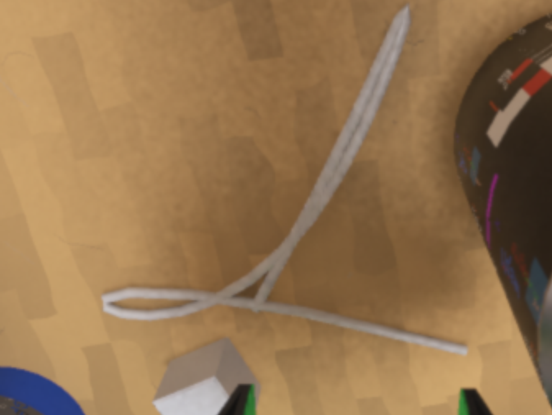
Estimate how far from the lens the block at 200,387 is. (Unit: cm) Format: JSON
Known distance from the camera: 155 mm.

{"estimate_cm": 15.5}

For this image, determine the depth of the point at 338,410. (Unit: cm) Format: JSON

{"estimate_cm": 17.5}

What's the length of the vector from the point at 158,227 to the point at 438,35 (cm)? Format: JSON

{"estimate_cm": 7.9}

